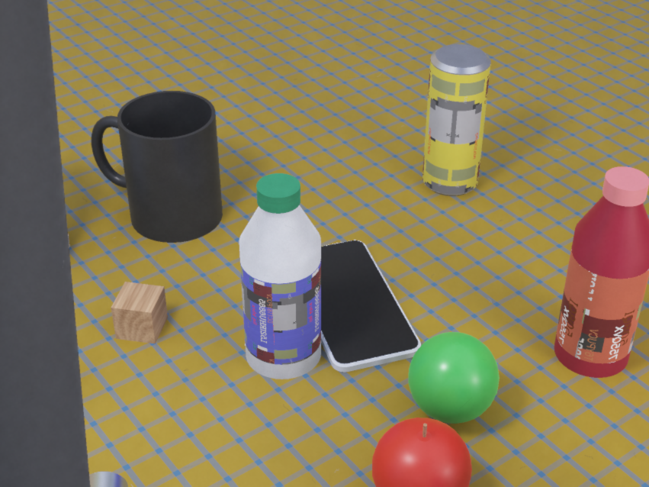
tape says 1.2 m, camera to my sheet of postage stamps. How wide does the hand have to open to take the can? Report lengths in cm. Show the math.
Distance: about 94.8 cm
Edges: (426, 117), (483, 122)
Span in the image = sqrt((483 - 426)^2 + (122 - 117)^2) = 57 px
Focal length: about 1050 px
Real span = distance * span in the image / focal length = 94.8 * 57 / 1050 = 5.1 cm
